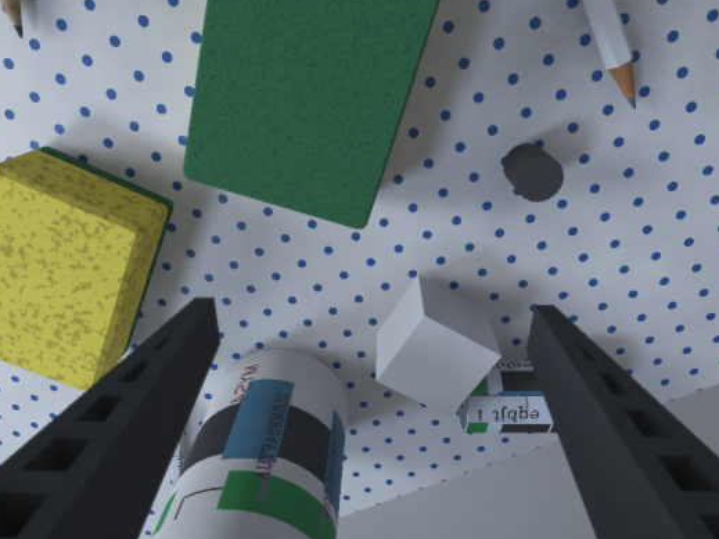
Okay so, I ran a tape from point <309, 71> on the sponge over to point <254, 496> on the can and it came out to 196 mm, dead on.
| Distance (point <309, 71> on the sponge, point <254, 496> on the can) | 196 mm |
